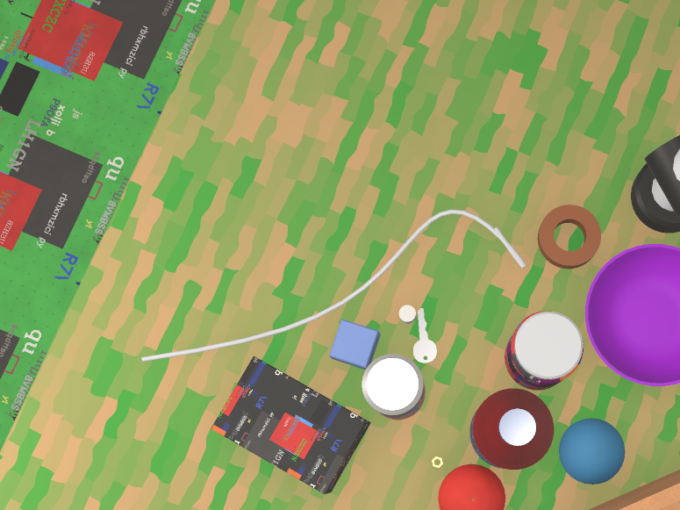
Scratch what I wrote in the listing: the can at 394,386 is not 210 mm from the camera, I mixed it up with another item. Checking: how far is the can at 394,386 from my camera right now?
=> About 1020 mm
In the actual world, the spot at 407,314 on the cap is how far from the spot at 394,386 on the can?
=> About 139 mm
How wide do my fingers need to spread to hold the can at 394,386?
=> About 57 mm
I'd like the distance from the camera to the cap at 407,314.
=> About 1145 mm
